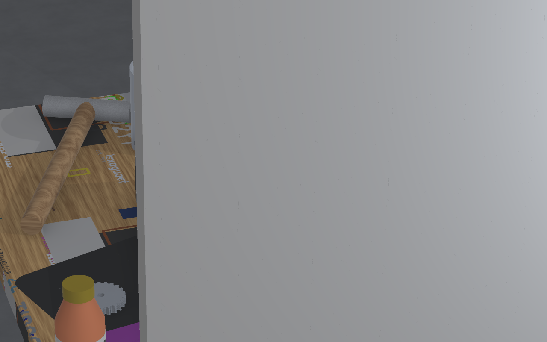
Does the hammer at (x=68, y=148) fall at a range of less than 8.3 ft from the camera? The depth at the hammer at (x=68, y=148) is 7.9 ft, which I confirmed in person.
yes
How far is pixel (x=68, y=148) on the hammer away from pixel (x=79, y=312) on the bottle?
1.8 ft
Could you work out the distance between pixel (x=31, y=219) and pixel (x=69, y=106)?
1 ft
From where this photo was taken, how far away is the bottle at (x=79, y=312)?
6.2 ft
